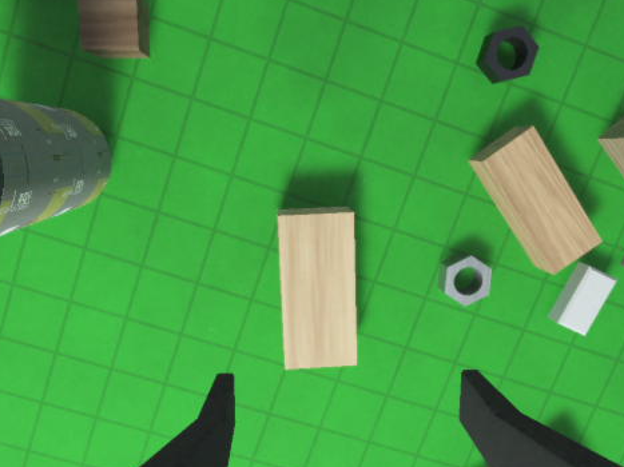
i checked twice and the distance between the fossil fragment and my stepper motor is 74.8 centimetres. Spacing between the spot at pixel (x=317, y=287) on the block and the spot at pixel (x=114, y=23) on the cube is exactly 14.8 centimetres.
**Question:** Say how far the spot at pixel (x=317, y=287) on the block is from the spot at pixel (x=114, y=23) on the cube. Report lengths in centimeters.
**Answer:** 14.8 centimetres, as you mentioned.

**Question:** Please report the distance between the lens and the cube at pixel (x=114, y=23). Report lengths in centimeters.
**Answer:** The camera is 23.7 centimetres from the cube at pixel (x=114, y=23).

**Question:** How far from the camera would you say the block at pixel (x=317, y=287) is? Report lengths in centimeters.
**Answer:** 26.5 centimetres.

